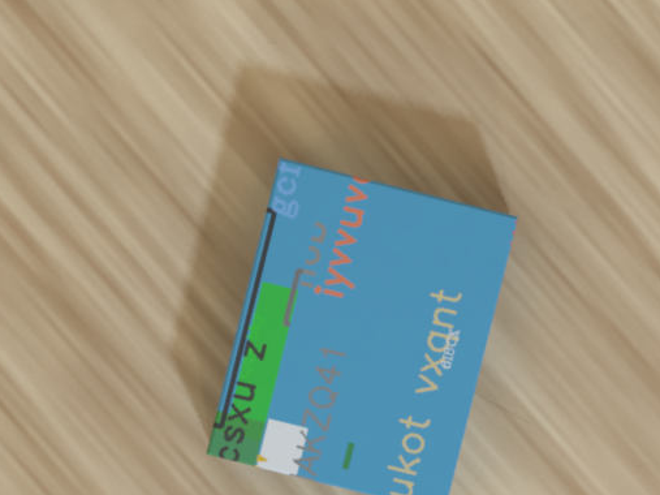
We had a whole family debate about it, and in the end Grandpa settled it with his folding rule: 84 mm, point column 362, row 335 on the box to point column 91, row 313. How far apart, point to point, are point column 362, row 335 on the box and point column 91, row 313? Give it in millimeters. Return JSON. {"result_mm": 84}
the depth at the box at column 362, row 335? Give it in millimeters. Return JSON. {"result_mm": 643}
